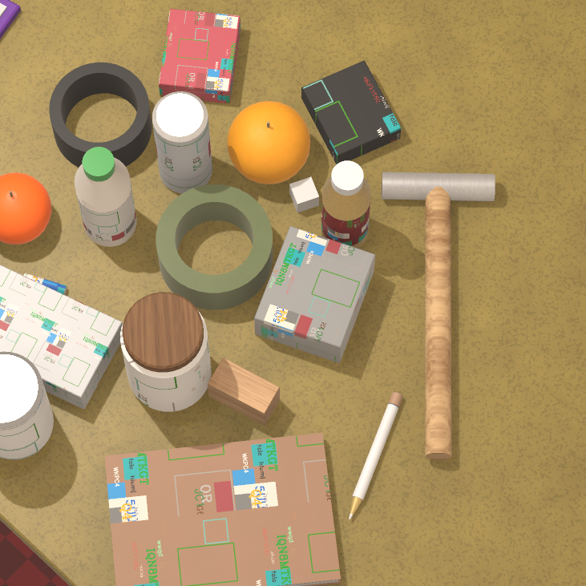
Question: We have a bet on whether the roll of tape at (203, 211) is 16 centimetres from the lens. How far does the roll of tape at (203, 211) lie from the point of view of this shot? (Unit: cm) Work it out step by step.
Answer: Physical size ≈ 11.1 cm
Endpoints: (156, 249), (272, 245)
Apparent size = sqrt((272 - 156)^2 + (249 - 245)^2) = 116 px
Focal length ≈ 2340 px
Depth = focal length * physical size / apparent size = 2340 * 11.1 / 116 = 223.9 cm
